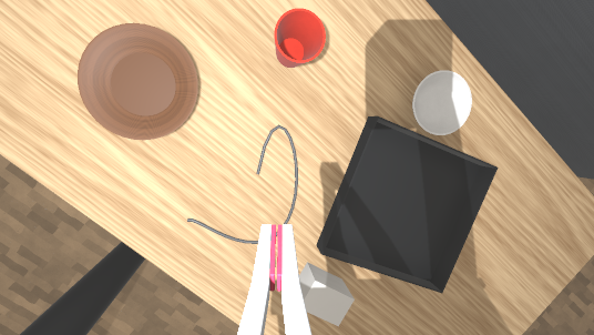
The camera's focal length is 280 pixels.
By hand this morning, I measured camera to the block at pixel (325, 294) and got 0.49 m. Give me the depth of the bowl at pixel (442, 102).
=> The camera is 0.541 m from the bowl at pixel (442, 102).
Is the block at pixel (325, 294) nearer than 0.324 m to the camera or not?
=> nope
